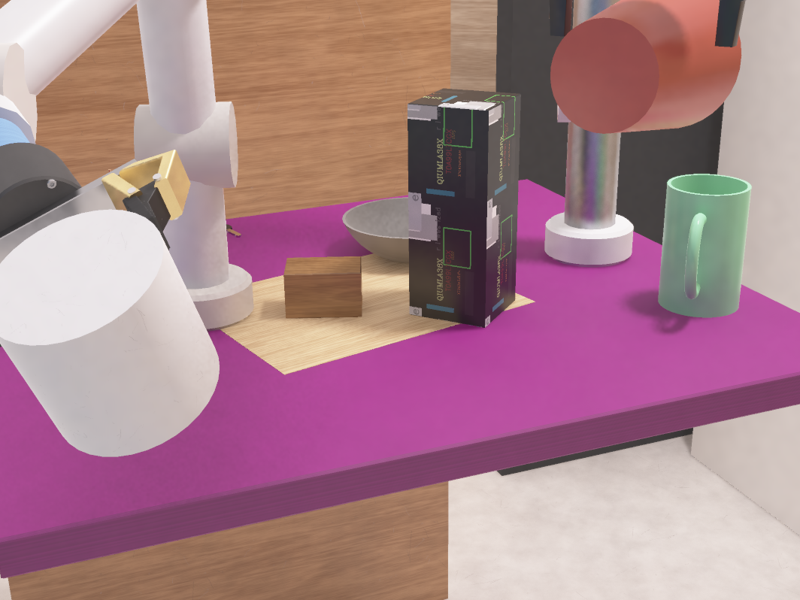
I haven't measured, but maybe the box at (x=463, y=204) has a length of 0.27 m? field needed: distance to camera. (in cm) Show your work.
Physical span ~ 20.4 cm
Edges: (458, 323), (464, 90)
Apparent span = sqrt((464 - 458)**2 + (323 - 90)**2) = 233 px
Focal length ~ 1110 px
Depth = focal length * physical span / apparent span = 1110 * 20.4 / 233 = 97.2 cm
